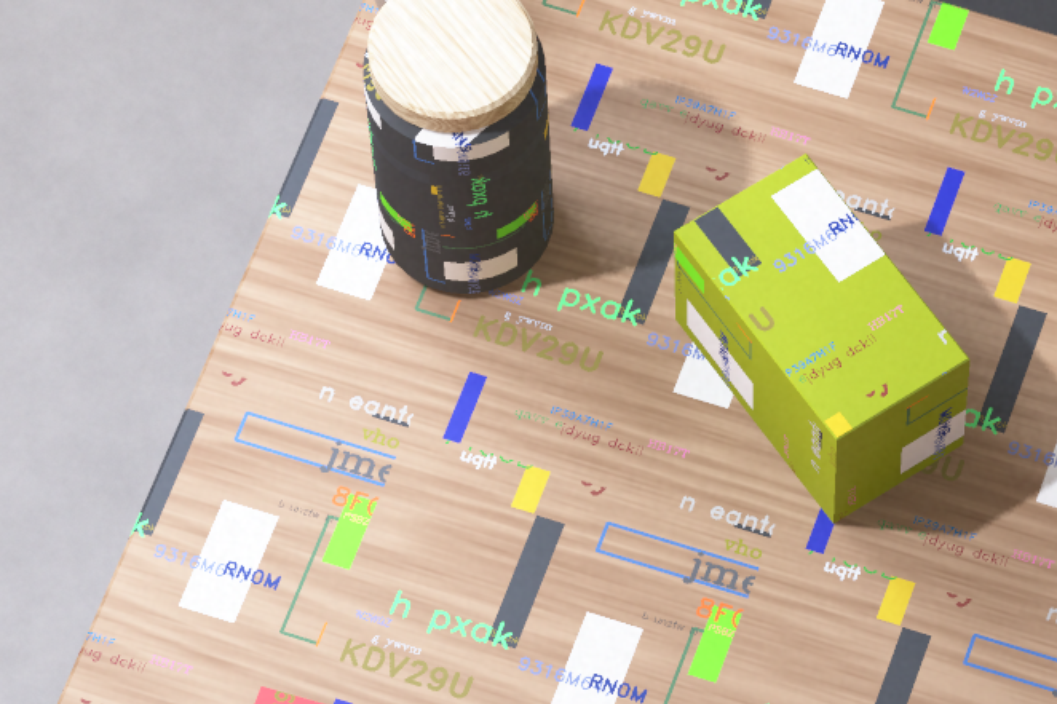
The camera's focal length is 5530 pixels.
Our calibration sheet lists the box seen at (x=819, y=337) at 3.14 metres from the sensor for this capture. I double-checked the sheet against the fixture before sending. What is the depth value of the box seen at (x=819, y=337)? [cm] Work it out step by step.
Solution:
Depth = 314.0 cm (given)
There's nothing to calculate: the depth is 314.0 cm.
